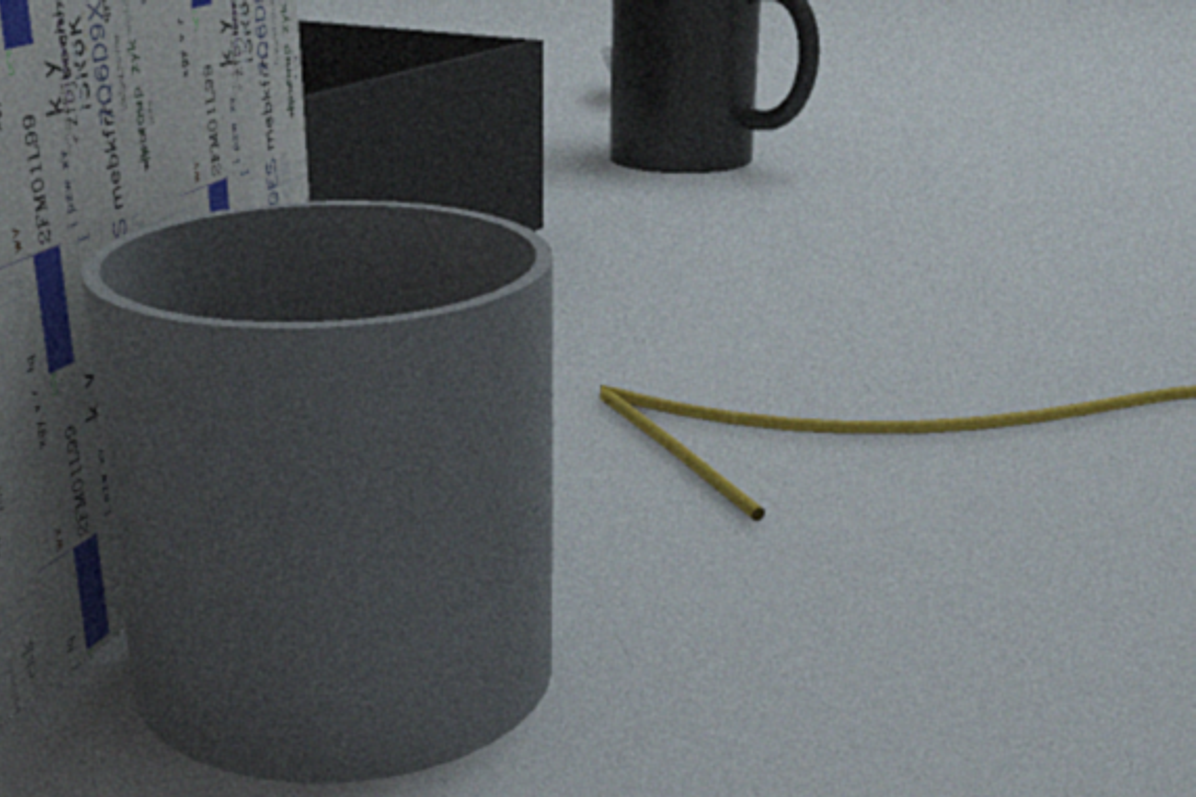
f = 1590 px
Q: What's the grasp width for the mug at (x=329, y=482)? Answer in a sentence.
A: The mug at (x=329, y=482) has a width of 81 mm.
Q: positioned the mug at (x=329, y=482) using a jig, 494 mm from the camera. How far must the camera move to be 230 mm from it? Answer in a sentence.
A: That comes to 264 mm.
